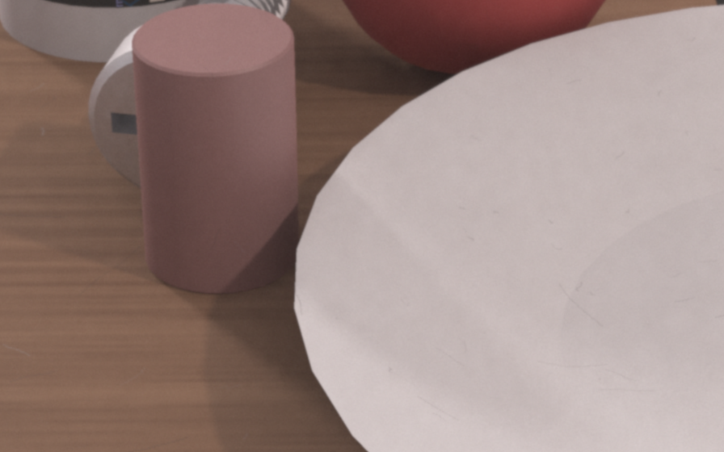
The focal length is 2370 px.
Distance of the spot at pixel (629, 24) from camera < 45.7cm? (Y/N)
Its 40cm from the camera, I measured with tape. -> Y
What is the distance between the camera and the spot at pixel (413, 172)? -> The depth is 36.3cm.
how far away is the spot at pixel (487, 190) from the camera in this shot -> It's 36.6cm away.
